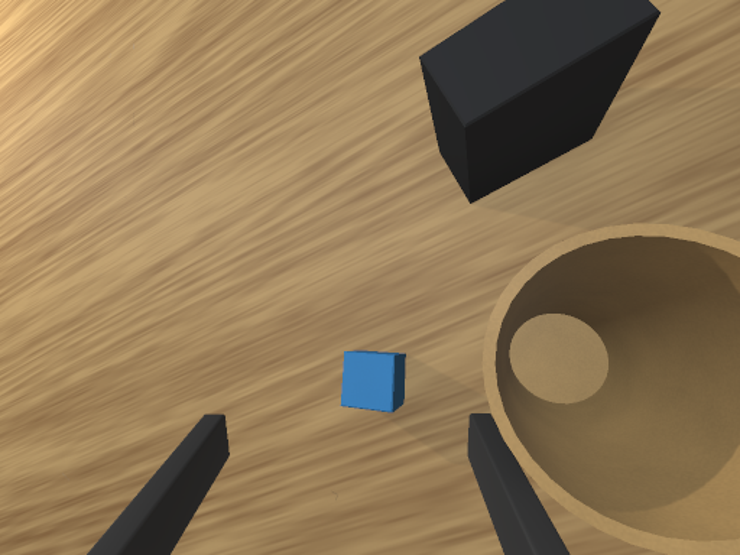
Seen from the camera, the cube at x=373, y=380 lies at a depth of 16 centimetres.
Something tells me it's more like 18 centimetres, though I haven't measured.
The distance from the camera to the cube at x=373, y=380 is 16 centimetres.
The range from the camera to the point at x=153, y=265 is 26 centimetres.
